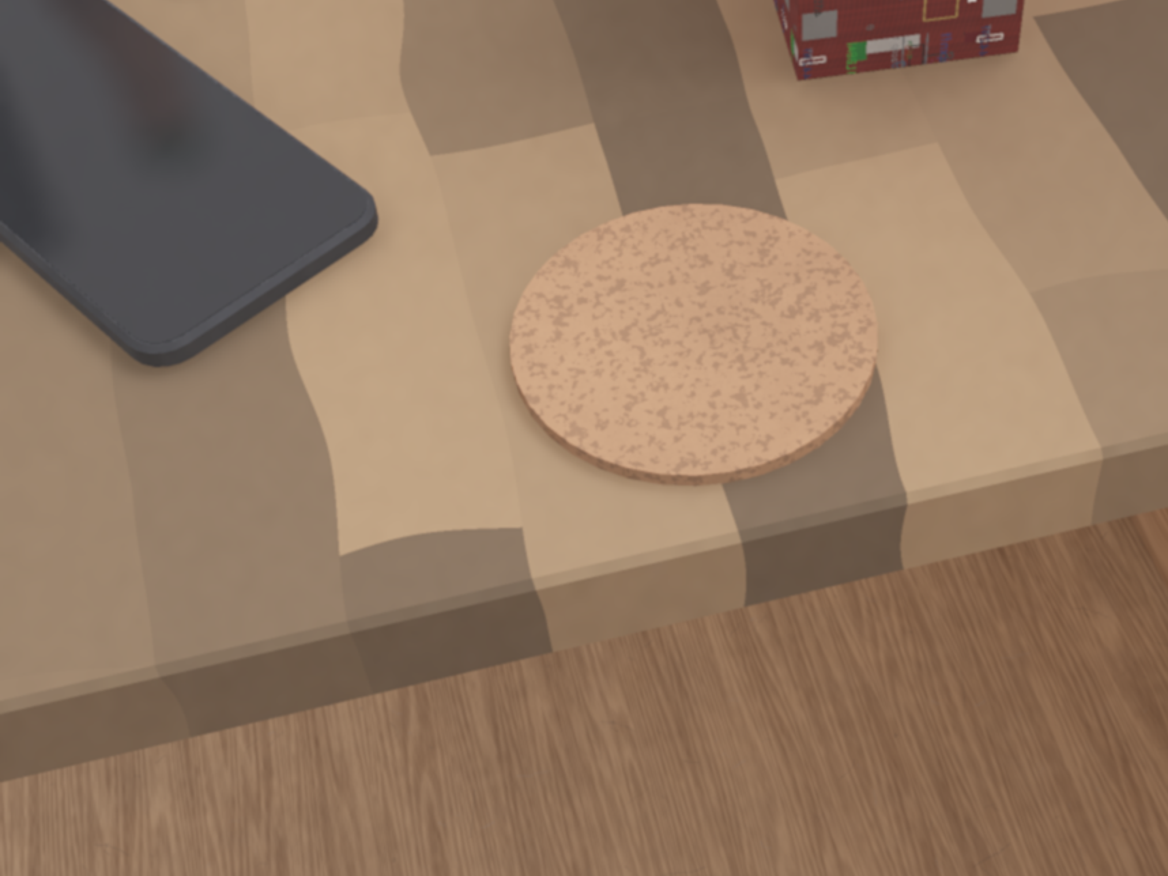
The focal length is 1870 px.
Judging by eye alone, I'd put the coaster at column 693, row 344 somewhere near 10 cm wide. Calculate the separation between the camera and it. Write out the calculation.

True size ≈ 8.9 cm
Opposite edges: (511, 344), (876, 344)
Apparent size = 876 − 511 = 365 px
Depth = focal length × true size ÷ apparent size = 1870 × 8.9 ÷ 365 = 45.6 cm
